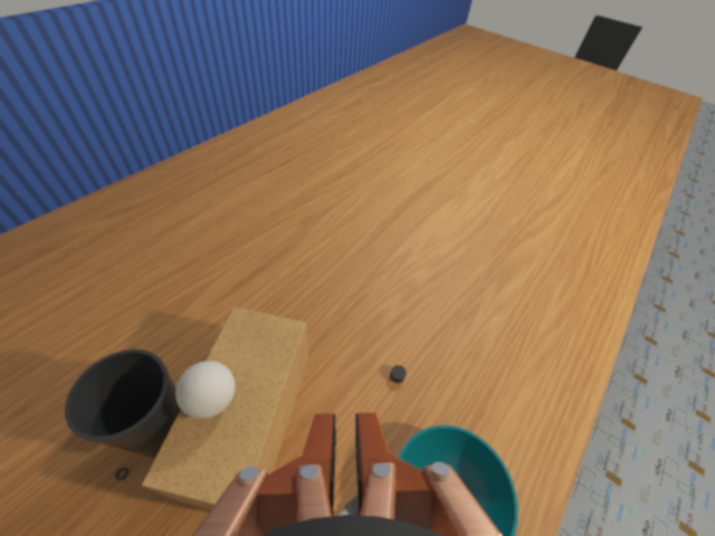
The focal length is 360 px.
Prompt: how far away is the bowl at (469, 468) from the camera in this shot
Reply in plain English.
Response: Measured from the camera, the bowl at (469, 468) is 34.6 centimeters away.

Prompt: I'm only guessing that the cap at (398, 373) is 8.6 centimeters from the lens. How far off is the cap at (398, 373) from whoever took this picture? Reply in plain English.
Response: Measured from the camera, the cap at (398, 373) is 40.1 centimeters away.

